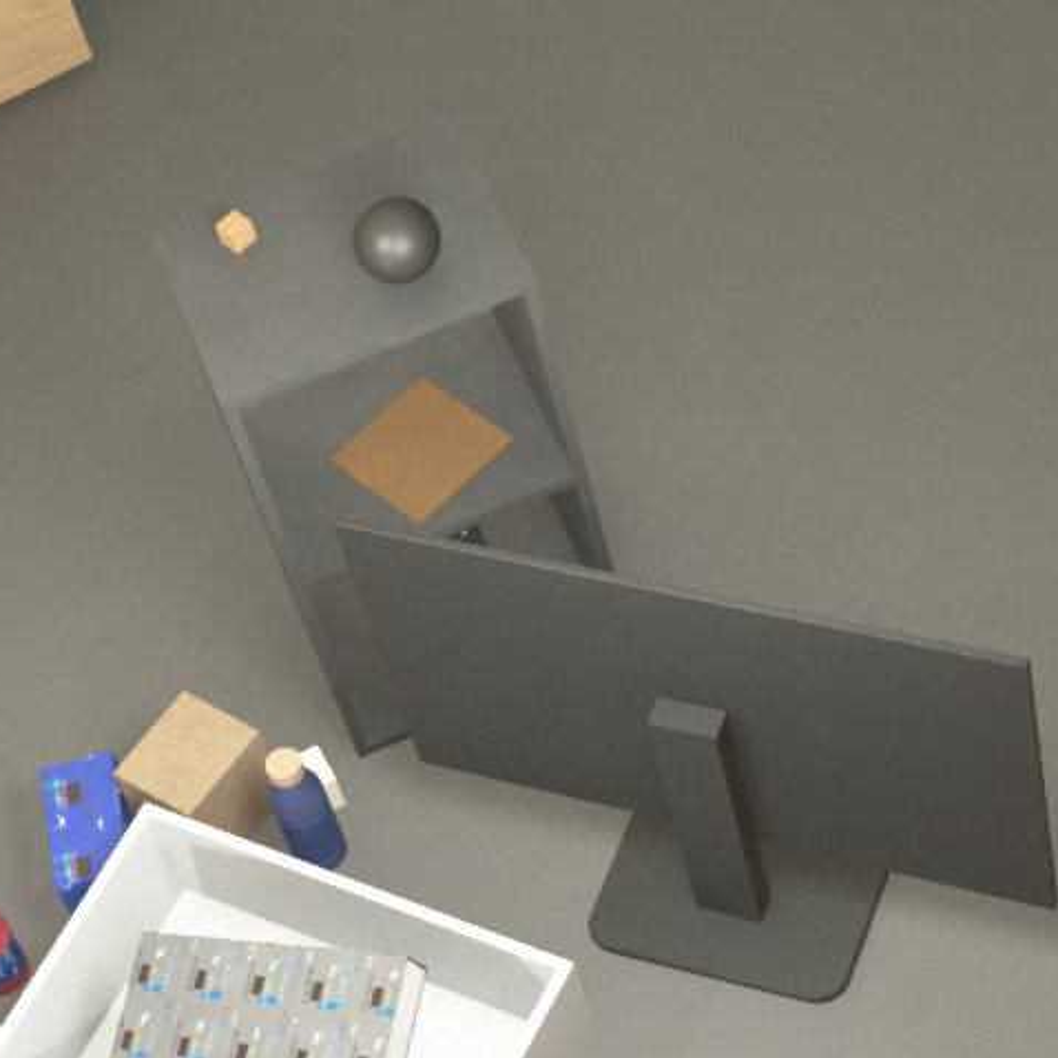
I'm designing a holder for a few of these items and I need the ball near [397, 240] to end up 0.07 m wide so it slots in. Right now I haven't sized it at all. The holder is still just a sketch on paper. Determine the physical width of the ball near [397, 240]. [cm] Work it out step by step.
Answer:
Distance from the camera ≈ 263.0 cm
Endpoints: (353, 239), (439, 239)
Span in the image = 439 - 353 = 86 px
Focal length ≈ 3510 px
Real span = distance from the camera × span in the image / focal length = 263.0 × 86 / 3510 = 6.4 cm
